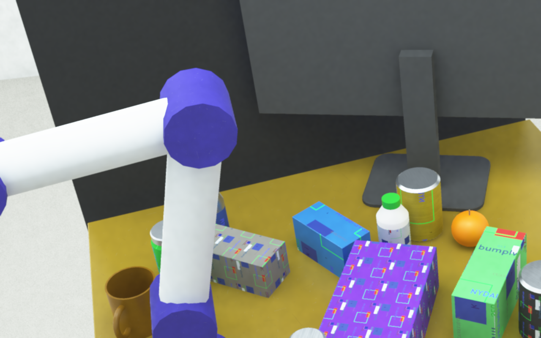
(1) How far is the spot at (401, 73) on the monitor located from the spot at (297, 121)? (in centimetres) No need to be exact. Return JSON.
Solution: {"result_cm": 30}
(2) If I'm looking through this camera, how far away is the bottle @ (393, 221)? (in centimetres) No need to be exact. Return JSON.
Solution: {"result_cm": 155}
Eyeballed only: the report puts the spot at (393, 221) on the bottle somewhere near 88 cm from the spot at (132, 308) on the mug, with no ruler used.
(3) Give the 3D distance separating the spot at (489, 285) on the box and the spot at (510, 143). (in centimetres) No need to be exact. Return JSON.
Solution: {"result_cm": 54}
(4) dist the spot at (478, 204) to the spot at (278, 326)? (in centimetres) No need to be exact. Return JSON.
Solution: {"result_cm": 44}
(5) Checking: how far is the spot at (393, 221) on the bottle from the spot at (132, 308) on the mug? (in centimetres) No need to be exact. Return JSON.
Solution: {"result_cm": 44}
